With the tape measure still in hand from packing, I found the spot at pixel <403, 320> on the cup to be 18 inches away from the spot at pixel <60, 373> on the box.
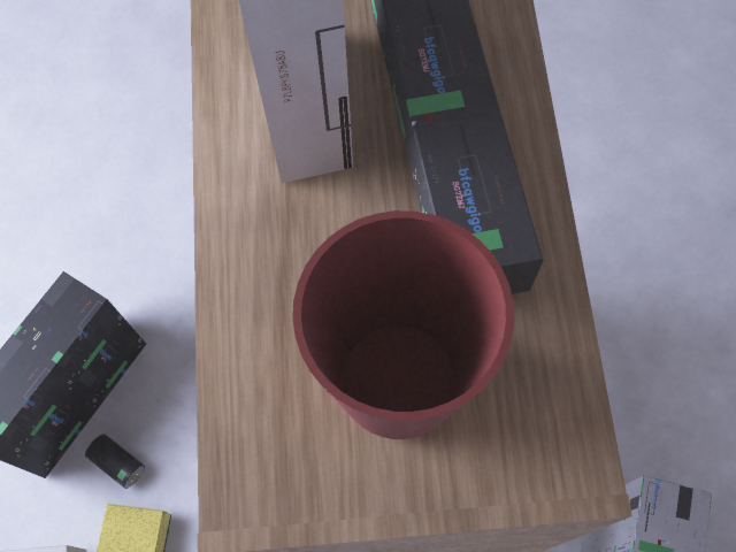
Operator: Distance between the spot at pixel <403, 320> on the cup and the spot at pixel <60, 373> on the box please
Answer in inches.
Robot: 18
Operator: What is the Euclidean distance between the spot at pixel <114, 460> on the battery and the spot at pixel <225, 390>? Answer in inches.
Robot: 19
